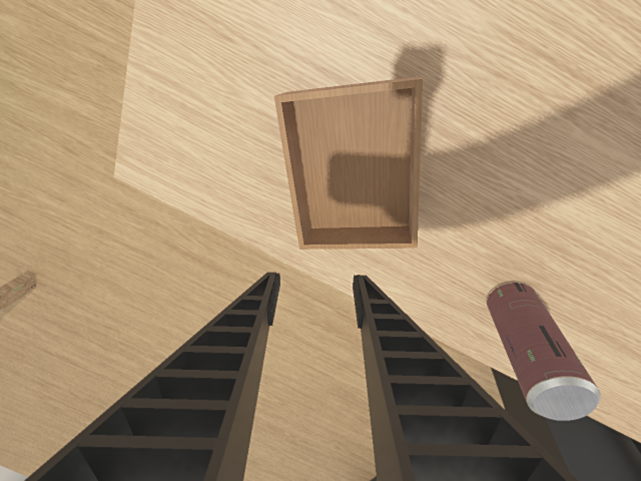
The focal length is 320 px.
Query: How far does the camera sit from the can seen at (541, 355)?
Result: 276 mm
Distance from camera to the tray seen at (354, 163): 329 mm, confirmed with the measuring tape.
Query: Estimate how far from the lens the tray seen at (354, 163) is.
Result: 329 mm
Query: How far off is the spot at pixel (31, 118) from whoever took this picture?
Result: 1227 mm
